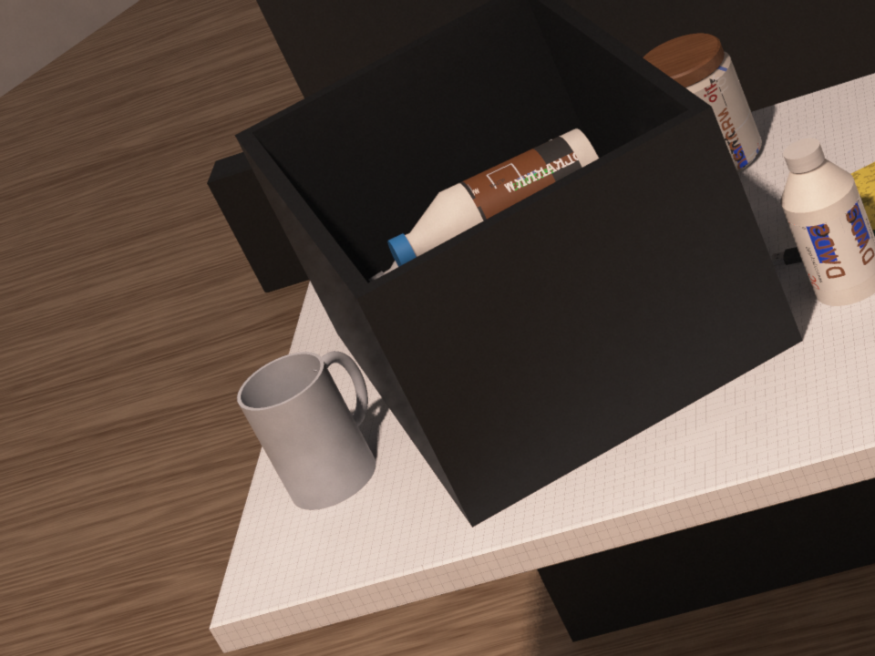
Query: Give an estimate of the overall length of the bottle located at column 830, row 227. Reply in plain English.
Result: Along its longest axis, the bottle located at column 830, row 227 measures 0.5 feet.
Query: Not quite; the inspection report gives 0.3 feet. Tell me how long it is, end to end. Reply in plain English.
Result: The span of the bottle located at column 830, row 227 along its longest direction is 0.3 feet.
